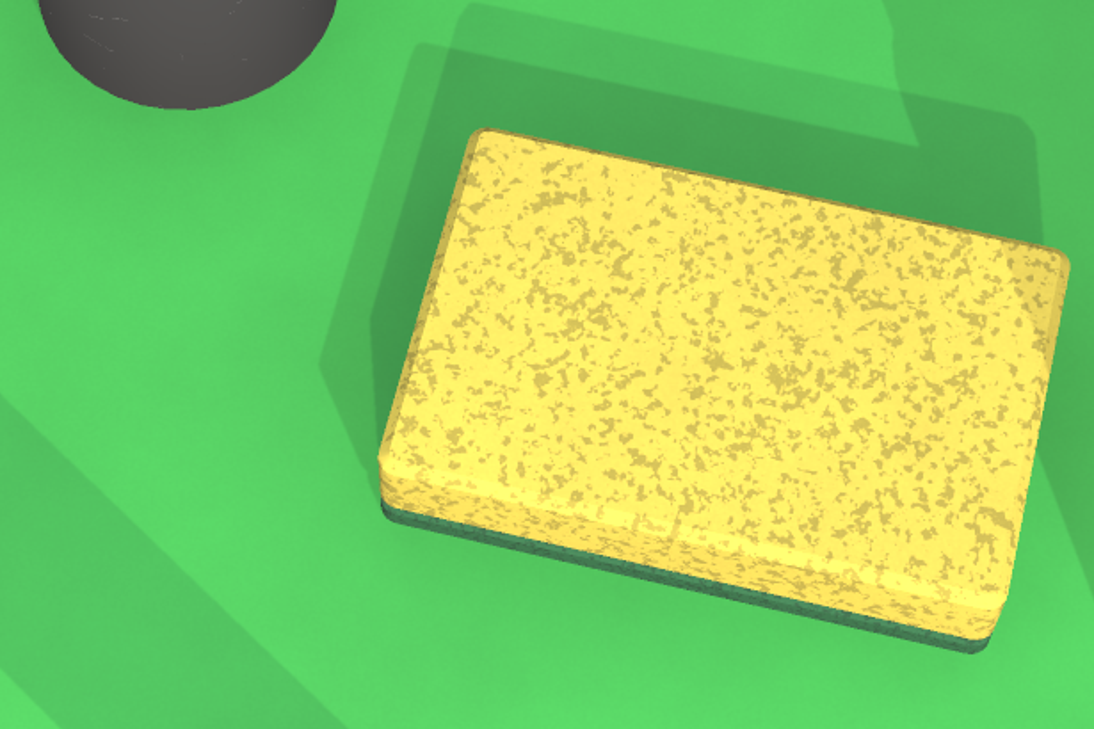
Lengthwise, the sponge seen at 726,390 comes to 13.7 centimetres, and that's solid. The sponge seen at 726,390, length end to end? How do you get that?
True size = 13.7 cm (given)
So the length is 13.7 cm.
